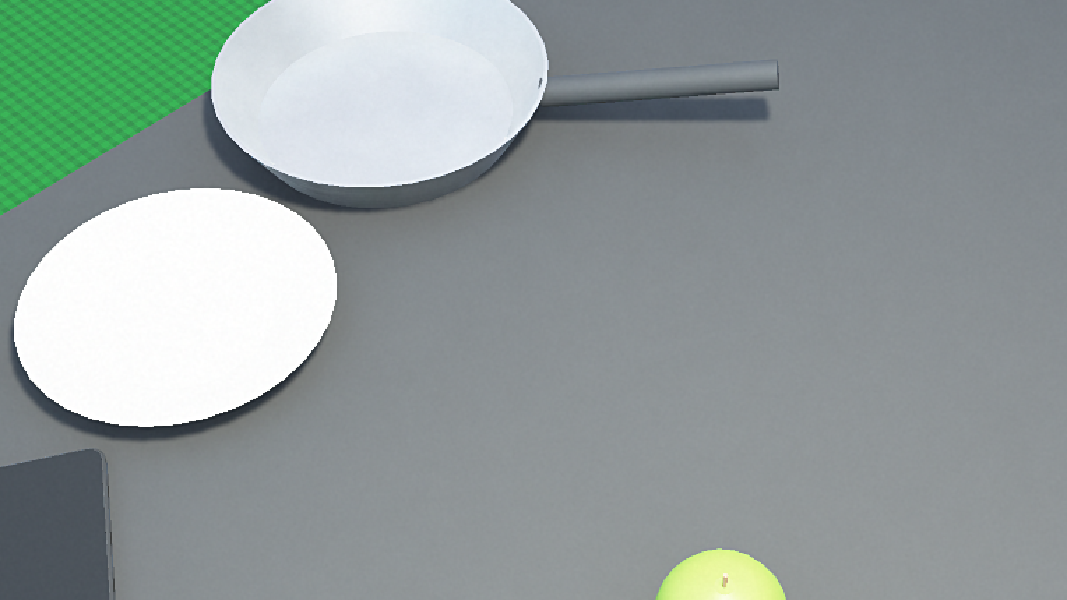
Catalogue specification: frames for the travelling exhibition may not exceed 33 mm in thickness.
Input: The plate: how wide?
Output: ~197 mm
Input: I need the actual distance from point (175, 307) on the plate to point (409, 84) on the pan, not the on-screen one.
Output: ~257 mm
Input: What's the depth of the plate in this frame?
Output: ~1059 mm
